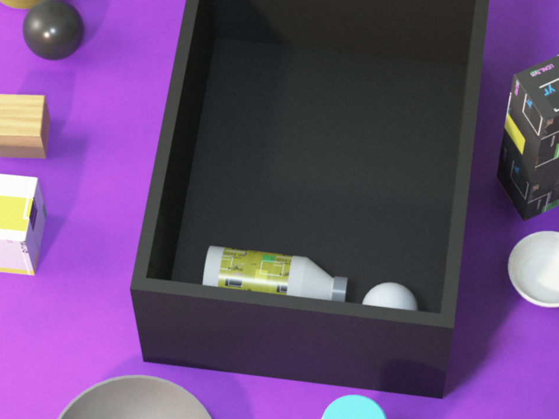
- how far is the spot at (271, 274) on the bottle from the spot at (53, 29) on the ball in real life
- Roughly 0.37 m.
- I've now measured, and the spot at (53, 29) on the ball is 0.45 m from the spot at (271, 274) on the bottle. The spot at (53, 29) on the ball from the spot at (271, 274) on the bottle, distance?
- 0.45 m.
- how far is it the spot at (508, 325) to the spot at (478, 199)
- Roughly 0.18 m.
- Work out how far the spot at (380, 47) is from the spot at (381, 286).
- Roughly 0.37 m.
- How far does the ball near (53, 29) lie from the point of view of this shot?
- Roughly 2.52 m.
